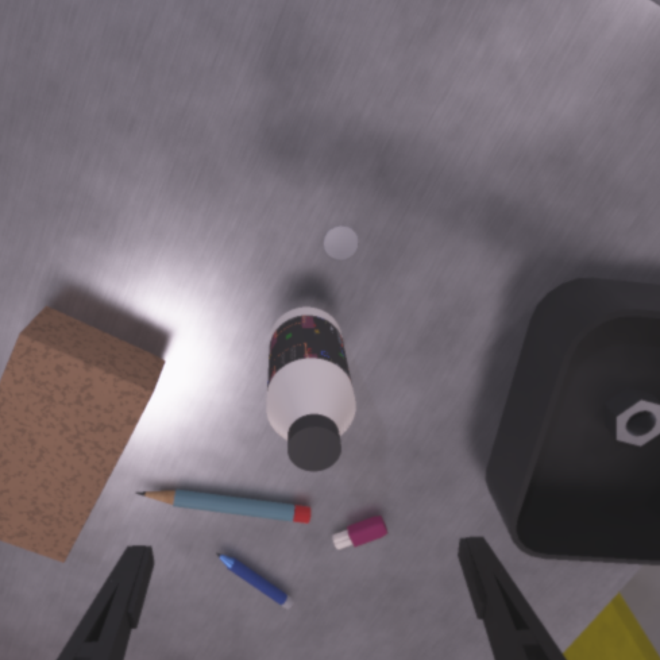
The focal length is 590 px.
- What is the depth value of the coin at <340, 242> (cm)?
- 42.1 cm.
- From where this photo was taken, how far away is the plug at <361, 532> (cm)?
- 52 cm.
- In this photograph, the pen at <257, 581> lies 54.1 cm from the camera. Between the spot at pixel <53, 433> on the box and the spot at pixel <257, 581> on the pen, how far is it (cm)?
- 23.8 cm.
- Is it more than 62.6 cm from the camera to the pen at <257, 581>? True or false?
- False.
